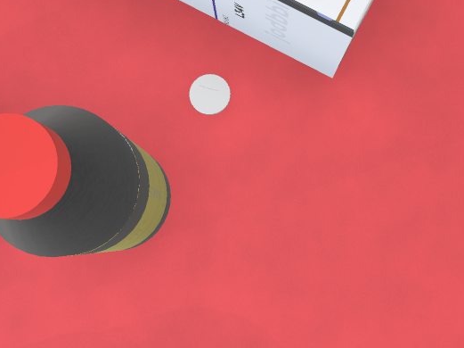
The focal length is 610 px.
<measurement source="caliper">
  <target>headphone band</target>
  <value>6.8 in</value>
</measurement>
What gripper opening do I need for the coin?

Close to 0.8 in.

